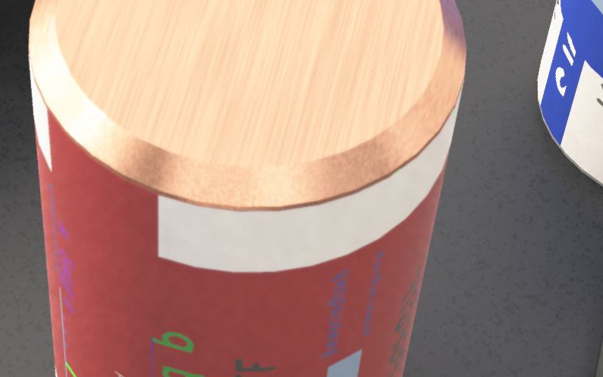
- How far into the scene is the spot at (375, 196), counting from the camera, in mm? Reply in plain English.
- Roughly 256 mm from the viewpoint.
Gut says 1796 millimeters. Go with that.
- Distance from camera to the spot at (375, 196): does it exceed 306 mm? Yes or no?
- No
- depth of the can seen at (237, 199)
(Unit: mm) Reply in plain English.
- 248 mm or so.
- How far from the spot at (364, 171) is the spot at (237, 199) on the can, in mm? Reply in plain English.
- It comes to 19 mm.
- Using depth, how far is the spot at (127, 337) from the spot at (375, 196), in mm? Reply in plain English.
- Close to 52 mm.
